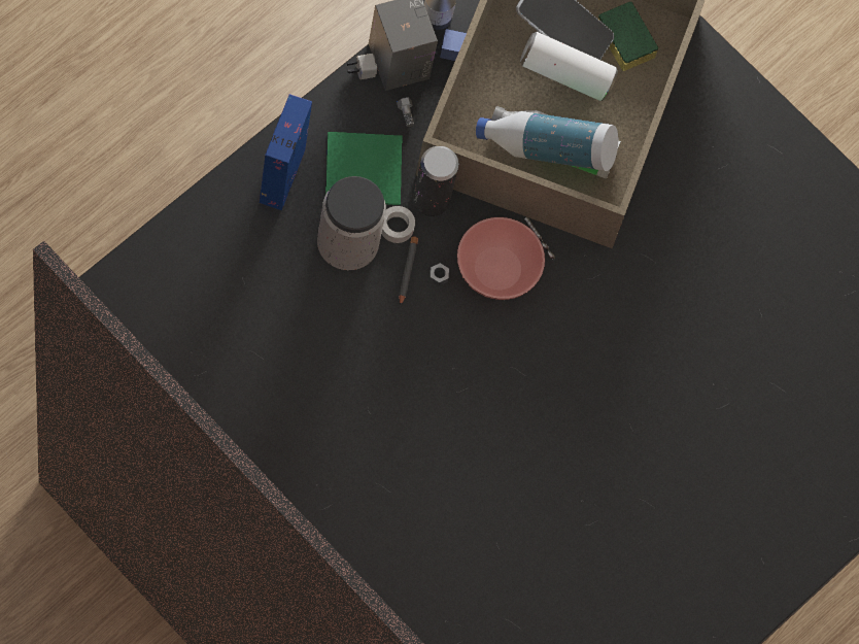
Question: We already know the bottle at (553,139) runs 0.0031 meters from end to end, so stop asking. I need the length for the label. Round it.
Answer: It looks closer to 0.2 meters, so I'd double-check that 0.0031 meters.

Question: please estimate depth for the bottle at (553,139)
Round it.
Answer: 5 meters

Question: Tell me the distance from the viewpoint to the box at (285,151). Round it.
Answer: 4.9 meters

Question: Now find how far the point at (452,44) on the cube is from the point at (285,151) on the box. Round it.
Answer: 0.4 meters

